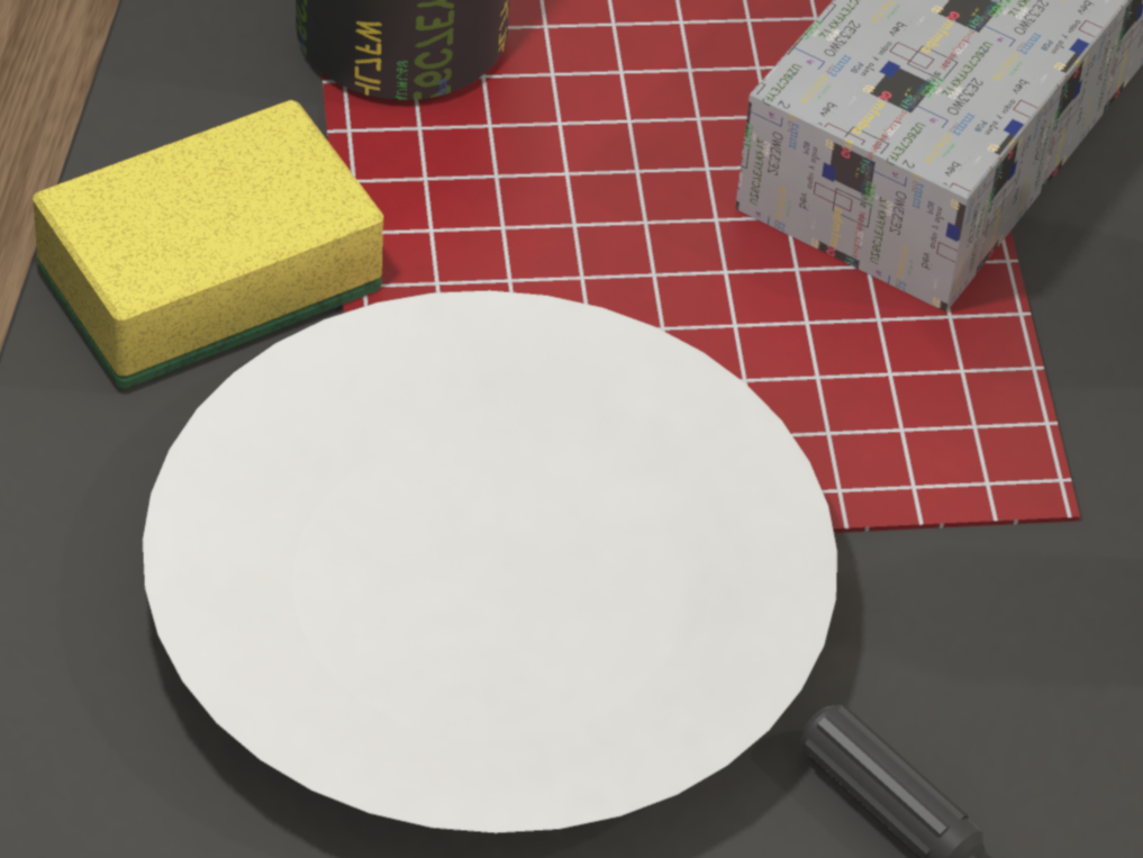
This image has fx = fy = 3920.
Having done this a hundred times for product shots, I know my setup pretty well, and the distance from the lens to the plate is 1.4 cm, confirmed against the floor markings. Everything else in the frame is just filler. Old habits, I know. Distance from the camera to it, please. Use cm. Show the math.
1.4 cm can't be right, so I'll go by the picture.
Actual size ≈ 24.4 cm
Opposite edges: (144, 561), (836, 561)
Size in the image = 836 − 144 = 692 px
Depth = focal length × actual size ÷ size in the image = 3920 × 24.4 ÷ 692 = 138.2 cm
